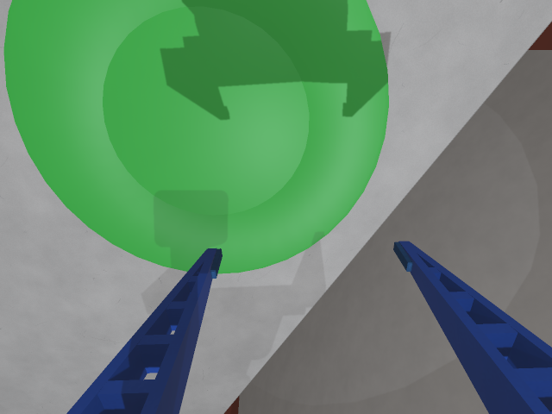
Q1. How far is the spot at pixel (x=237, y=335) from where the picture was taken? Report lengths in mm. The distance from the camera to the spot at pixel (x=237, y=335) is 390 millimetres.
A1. 390 millimetres

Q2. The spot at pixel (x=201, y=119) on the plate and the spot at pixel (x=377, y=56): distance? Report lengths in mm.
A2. around 150 millimetres

